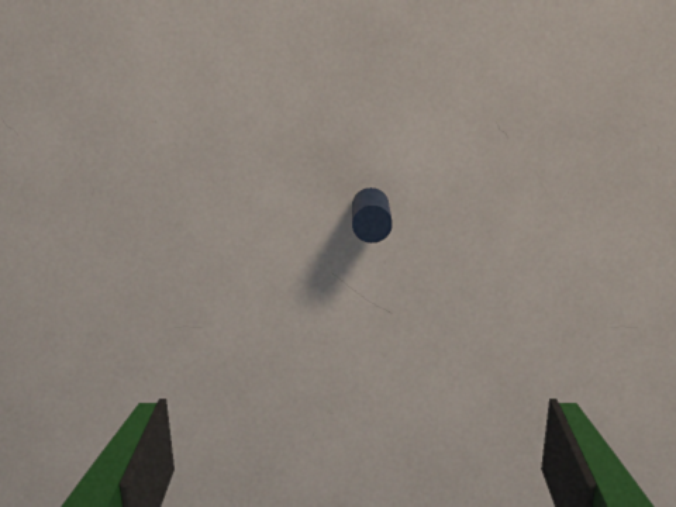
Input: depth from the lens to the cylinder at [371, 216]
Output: 35.2 centimetres
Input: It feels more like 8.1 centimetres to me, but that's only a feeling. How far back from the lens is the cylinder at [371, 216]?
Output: 35.2 centimetres
